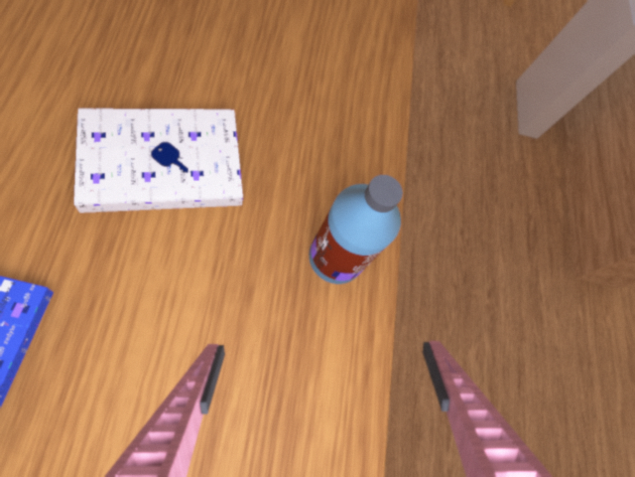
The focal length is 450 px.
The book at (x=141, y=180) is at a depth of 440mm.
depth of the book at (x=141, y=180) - 440mm
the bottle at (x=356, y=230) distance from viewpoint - 357mm
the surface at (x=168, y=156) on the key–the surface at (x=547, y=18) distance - 2026mm
